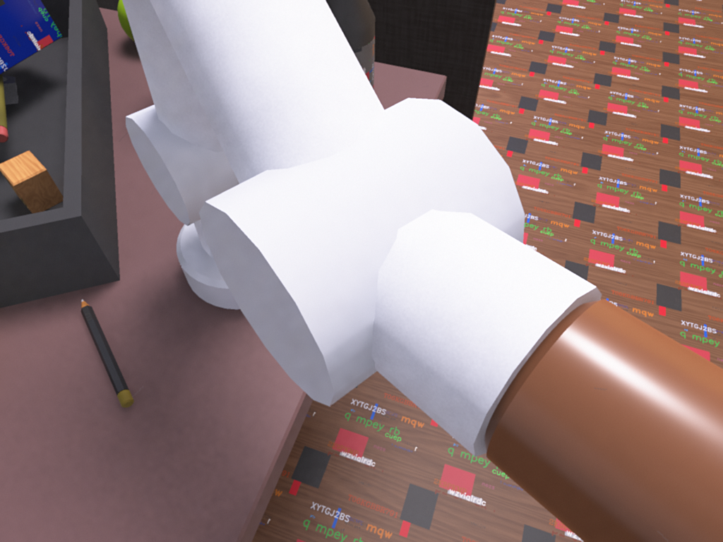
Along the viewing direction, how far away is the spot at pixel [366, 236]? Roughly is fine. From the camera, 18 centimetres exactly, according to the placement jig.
Along the camera's viewing axis, the spot at pixel [366, 236] is 18 centimetres out.
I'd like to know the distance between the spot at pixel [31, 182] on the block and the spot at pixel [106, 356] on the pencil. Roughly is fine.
The segment joining the spot at pixel [31, 182] on the block and the spot at pixel [106, 356] on the pencil has a length of 22 centimetres.
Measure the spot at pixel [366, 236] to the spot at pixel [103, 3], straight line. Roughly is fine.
Measured in 3D, the distance from the spot at pixel [366, 236] to the spot at pixel [103, 3] is 143 centimetres.
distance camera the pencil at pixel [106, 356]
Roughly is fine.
The pencil at pixel [106, 356] sits 48 centimetres from the camera.
